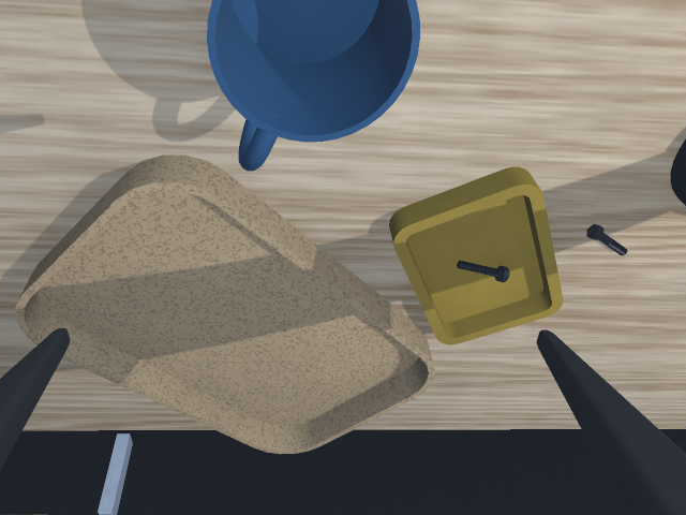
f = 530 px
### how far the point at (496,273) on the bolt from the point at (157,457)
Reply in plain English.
I get 73.1 inches.

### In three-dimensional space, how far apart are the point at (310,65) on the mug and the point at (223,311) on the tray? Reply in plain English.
roughly 7.8 inches

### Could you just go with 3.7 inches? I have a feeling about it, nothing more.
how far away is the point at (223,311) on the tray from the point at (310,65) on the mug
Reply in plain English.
Around 7.8 inches, point to point.

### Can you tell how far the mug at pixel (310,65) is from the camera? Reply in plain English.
10.6 inches.

